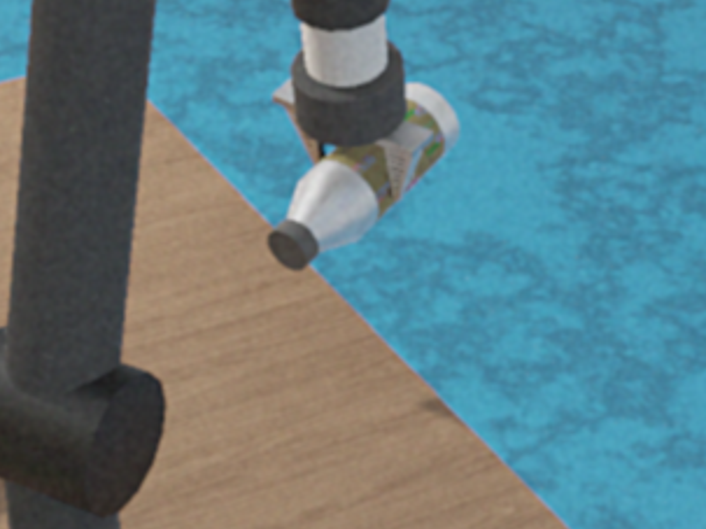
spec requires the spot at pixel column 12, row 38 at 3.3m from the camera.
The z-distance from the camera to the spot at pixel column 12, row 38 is 3.07m.
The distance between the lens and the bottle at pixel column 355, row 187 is 1.32m.
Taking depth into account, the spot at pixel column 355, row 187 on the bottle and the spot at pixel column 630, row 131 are 1.62m apart.
